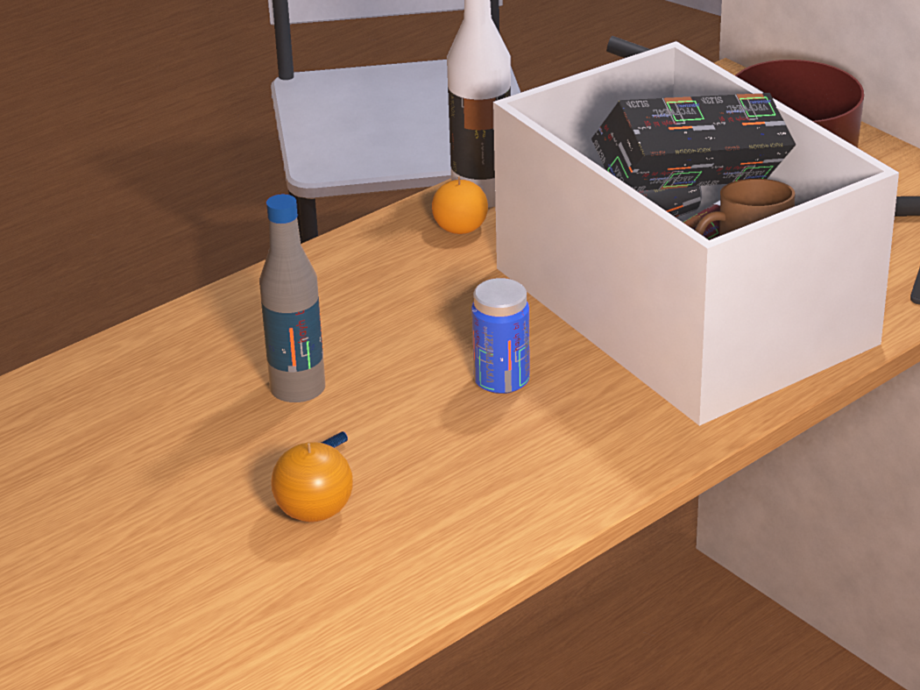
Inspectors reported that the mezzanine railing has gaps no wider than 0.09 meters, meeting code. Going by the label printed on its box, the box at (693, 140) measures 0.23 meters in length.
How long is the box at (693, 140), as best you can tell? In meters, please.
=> 0.23 meters.
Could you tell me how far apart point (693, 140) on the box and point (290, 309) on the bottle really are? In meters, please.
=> 0.47 meters.
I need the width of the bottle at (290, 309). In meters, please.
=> 0.06 meters.
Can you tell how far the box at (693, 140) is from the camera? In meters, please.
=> 2.28 meters.
